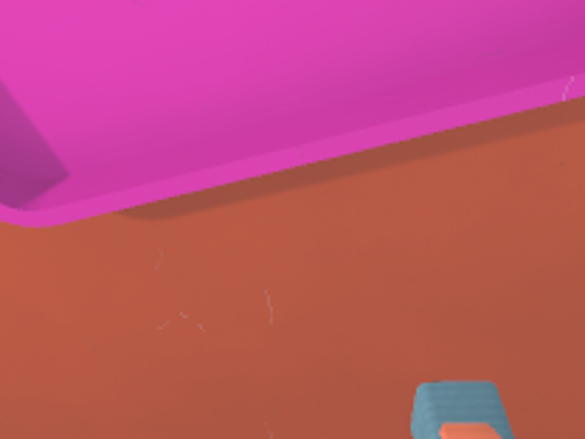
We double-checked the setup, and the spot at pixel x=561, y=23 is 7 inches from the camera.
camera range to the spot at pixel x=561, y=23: 7 inches.
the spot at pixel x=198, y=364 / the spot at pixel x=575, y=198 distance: 5 inches.
